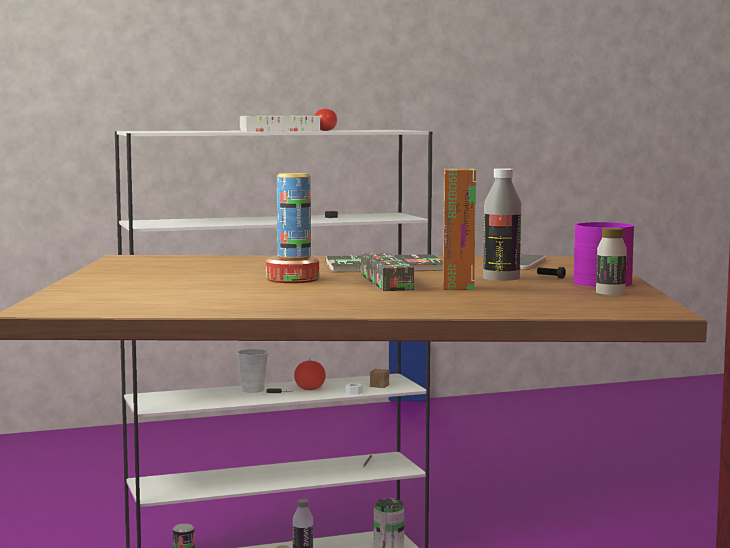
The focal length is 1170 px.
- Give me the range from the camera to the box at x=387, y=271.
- It's 1.76m away.
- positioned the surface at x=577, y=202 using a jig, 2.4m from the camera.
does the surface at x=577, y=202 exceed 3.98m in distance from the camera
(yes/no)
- no
